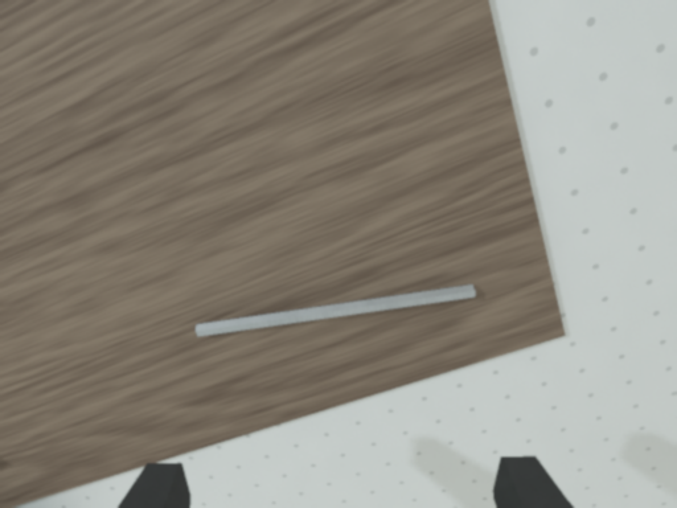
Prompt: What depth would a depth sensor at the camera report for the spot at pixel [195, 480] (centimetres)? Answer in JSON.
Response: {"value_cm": 17.2}

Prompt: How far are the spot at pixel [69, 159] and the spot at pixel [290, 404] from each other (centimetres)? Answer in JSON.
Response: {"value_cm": 9.8}

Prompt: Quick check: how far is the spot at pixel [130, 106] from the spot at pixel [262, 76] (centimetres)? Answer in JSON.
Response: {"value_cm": 3.2}

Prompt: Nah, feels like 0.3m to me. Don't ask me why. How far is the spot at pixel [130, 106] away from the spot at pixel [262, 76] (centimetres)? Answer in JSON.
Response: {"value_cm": 3.2}

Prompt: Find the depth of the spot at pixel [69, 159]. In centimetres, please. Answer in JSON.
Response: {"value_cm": 10.9}

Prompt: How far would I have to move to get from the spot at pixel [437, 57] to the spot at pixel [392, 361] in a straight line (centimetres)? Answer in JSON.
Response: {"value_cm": 8.9}

